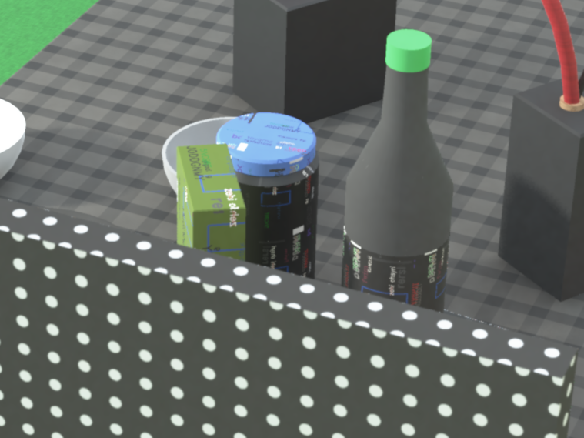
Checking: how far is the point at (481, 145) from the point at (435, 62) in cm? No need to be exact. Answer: 16
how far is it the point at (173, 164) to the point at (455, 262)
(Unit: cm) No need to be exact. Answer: 26
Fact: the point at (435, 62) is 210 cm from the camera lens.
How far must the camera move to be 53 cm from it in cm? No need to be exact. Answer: 157
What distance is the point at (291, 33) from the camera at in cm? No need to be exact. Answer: 192
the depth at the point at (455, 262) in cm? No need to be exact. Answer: 179
